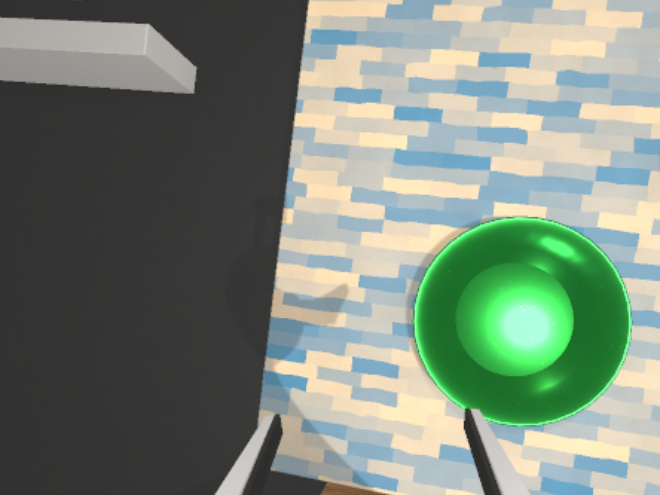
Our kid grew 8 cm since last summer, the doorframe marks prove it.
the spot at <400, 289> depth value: 37 cm
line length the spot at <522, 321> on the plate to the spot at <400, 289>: 13 cm
